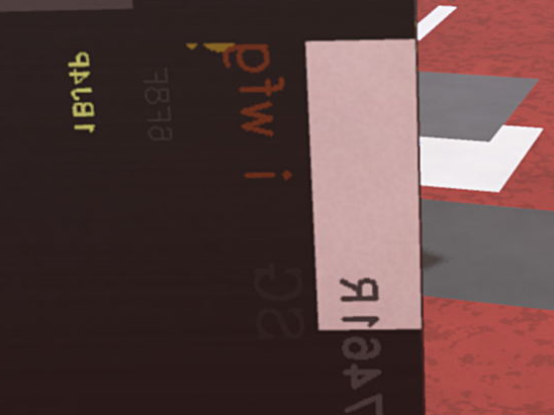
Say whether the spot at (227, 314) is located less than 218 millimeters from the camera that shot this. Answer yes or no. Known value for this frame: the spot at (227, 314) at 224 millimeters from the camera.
No.
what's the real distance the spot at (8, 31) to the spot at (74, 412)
I get 60 millimeters.
